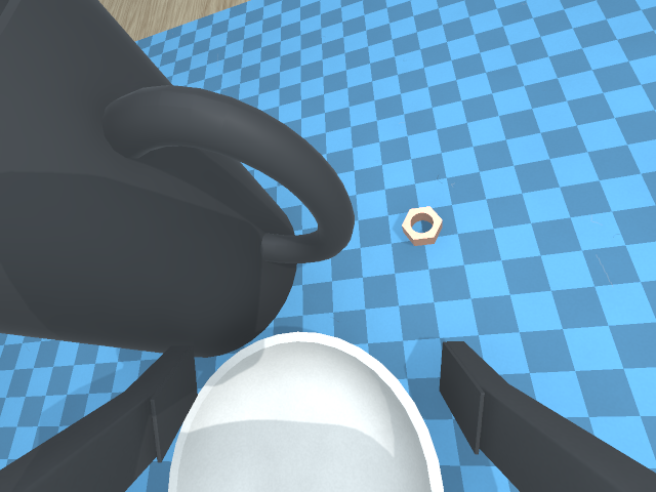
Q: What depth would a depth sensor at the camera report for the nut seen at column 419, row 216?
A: 133 mm
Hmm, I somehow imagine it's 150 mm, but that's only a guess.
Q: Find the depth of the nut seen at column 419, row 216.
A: 133 mm
